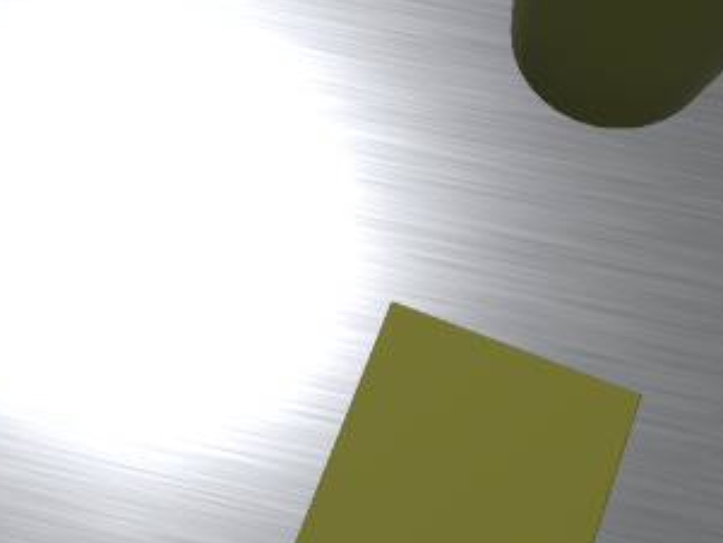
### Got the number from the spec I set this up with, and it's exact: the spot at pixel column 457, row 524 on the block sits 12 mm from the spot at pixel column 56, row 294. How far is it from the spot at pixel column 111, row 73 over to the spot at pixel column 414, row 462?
It comes to 14.6 centimetres.

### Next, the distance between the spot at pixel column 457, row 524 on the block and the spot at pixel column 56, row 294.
It looks closer to 12.5 centimetres, so I'd double-check that 12 mm.

